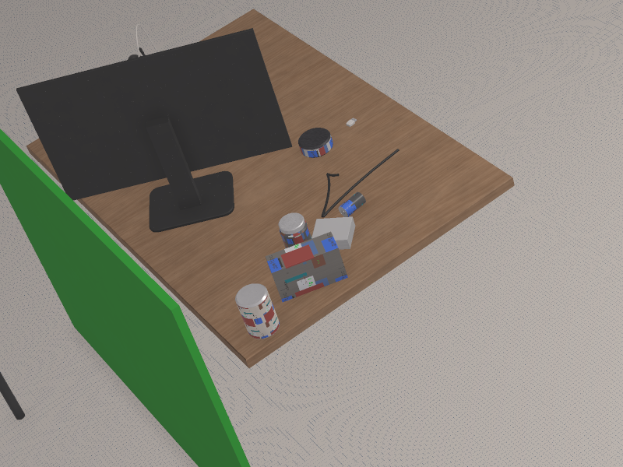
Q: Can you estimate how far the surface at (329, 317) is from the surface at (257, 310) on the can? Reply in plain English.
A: The distance from the surface at (257, 310) on the can to the surface at (329, 317) is 1.03 meters.
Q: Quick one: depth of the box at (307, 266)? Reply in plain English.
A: Measured from the camera, the box at (307, 266) is 3.32 meters away.
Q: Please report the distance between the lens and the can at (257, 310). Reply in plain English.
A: In camera coordinates, the can at (257, 310) has a depth of 3.24 meters.
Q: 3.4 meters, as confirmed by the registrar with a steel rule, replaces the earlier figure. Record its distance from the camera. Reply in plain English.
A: The range from the camera to the can at (257, 310) is 3.4 meters.
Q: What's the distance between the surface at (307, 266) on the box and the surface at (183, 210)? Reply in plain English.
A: From the surface at (307, 266) on the box to the surface at (183, 210) it is 0.52 meters.
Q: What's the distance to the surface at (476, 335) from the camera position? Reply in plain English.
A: The depth of the surface at (476, 335) is 4.26 meters.
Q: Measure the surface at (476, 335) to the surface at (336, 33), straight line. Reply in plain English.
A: As the crow flies, the surface at (476, 335) to the surface at (336, 33) is 1.71 meters.
